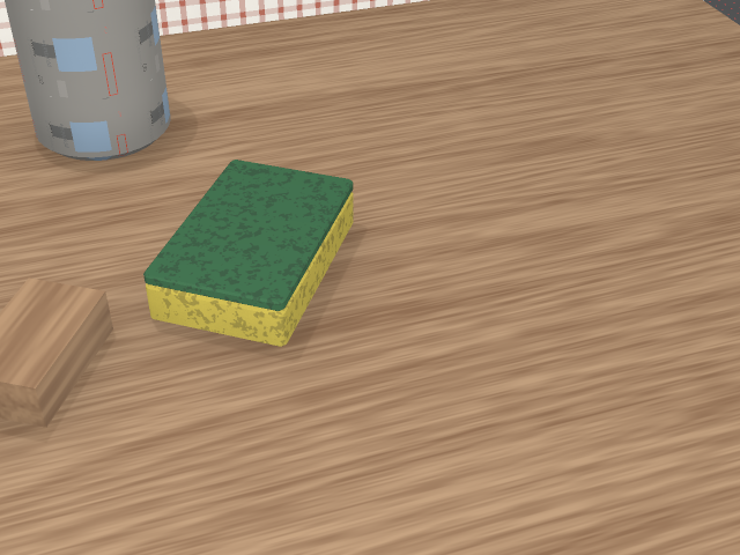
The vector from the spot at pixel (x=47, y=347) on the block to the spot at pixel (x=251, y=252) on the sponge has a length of 10.7 cm.
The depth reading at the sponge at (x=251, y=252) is 49.3 cm.
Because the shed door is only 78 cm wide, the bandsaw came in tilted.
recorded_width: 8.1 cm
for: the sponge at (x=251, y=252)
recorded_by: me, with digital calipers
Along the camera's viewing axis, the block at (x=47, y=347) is 44.5 cm out.
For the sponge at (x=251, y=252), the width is 8.1 cm.
